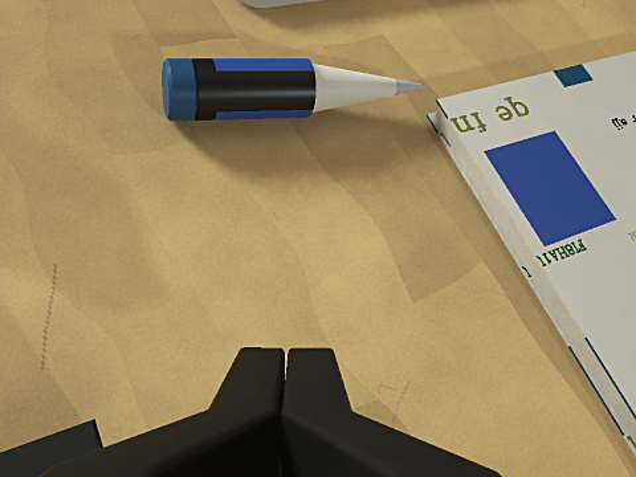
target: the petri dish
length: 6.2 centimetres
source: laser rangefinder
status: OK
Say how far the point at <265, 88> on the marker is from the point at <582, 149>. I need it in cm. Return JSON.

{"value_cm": 11.4}

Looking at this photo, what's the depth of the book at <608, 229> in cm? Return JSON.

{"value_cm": 21.6}

